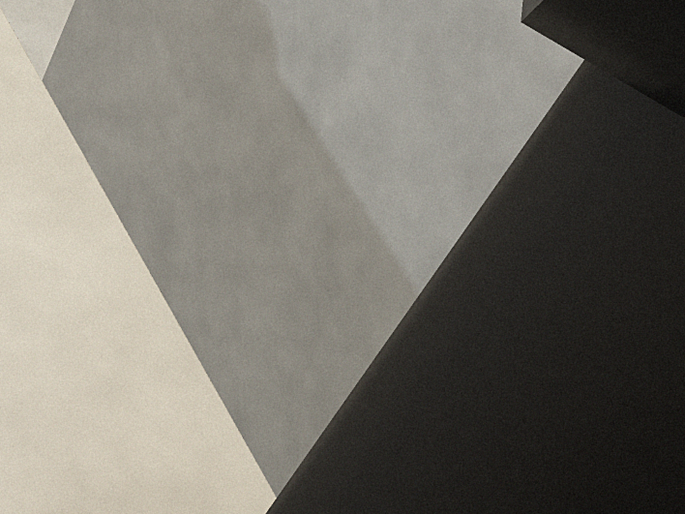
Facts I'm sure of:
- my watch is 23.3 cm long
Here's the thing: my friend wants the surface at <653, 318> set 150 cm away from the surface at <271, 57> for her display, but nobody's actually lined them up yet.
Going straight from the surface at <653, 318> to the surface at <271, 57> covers 116.2 cm.
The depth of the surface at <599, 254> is 31.3 cm.
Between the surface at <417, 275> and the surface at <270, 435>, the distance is 26.7 cm.
